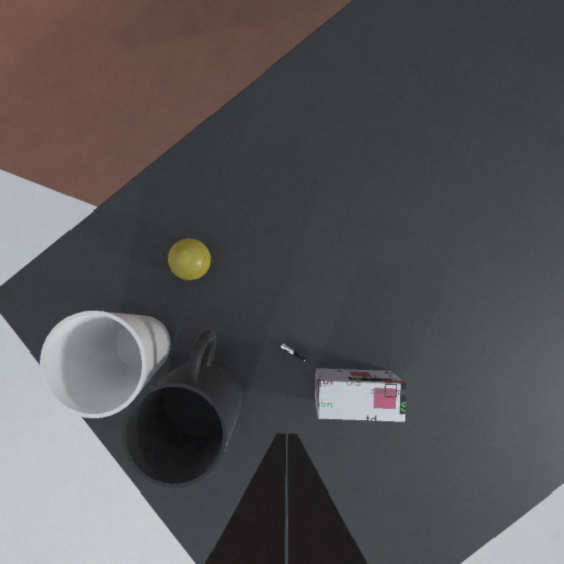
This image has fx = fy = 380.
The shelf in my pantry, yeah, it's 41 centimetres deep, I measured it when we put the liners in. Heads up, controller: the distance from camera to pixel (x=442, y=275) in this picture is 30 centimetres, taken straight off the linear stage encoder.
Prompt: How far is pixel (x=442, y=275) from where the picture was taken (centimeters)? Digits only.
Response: 30

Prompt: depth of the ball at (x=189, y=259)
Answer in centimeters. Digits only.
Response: 27.3

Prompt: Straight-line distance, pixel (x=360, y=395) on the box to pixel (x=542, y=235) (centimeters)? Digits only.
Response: 19.5

